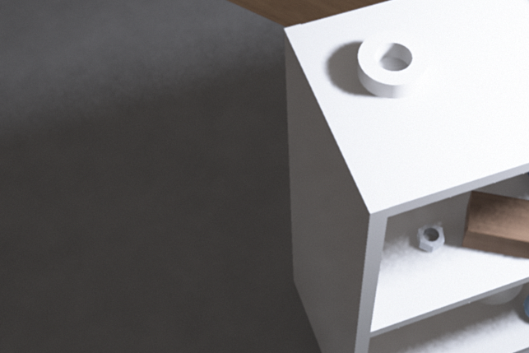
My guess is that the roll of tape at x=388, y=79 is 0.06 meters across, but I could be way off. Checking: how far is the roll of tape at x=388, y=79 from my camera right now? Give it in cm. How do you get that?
Real span ≈ 5.7 cm
Opposite edges: (358, 62), (427, 66)
Span in the image = √((427 − 358)² + (66 − 62)²) = 69 px
Focal length ≈ 870 px
Distance = focal length × real span / span in the image = 870 × 5.7 / 69 = 71.9 cm
